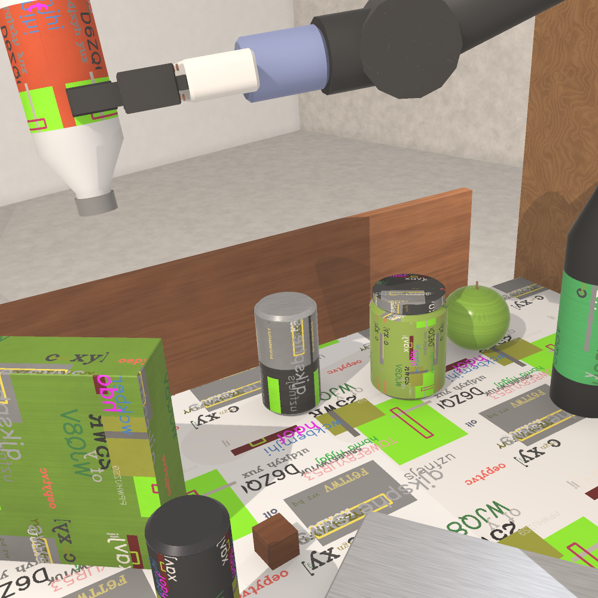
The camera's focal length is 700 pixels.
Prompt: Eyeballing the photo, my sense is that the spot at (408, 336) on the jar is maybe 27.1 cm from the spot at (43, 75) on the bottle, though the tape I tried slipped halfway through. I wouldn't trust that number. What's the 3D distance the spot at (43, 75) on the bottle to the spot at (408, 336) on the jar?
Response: 43.2 cm.

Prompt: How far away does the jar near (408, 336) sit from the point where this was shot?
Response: 73.6 cm.

